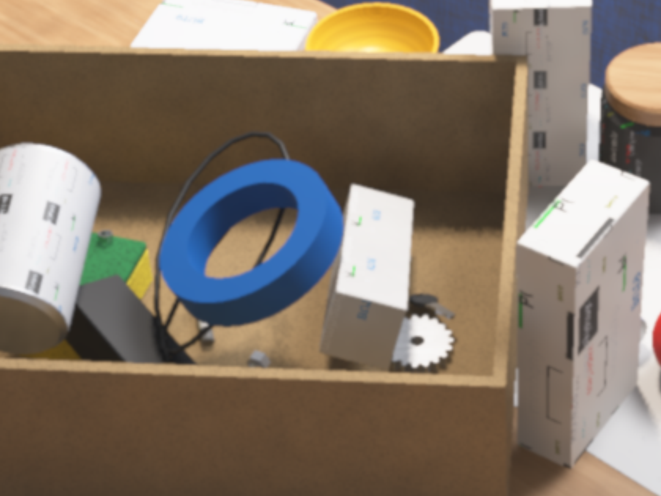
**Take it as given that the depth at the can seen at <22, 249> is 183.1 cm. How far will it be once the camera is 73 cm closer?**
Going by the figure you gave, it's 110.1 cm.

